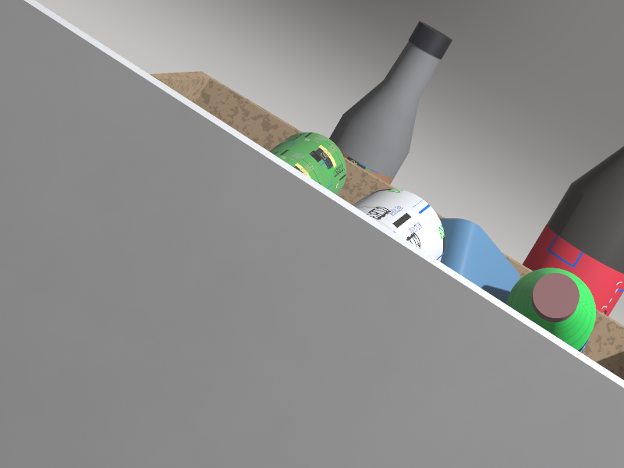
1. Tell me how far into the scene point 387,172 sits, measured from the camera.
Approximately 1678 mm.
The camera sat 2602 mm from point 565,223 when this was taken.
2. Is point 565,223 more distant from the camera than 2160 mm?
Yes.
